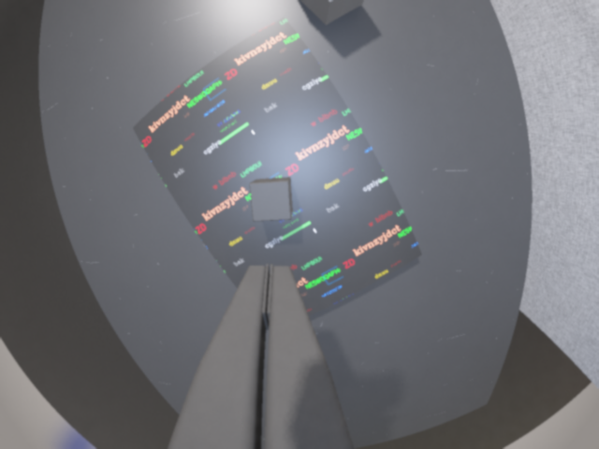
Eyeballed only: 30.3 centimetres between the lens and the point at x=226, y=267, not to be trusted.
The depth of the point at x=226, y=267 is 20.6 centimetres.
